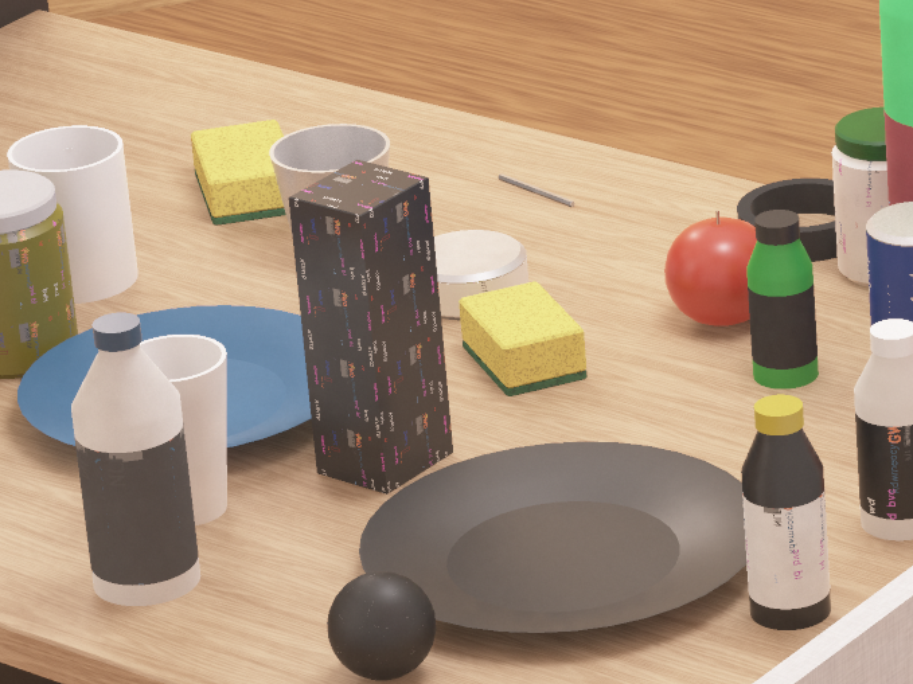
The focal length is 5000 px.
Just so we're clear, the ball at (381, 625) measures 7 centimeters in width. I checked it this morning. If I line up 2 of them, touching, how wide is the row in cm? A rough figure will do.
14 centimeters
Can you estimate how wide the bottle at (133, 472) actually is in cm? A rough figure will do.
7 centimeters
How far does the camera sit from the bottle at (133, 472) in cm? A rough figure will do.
335 centimeters
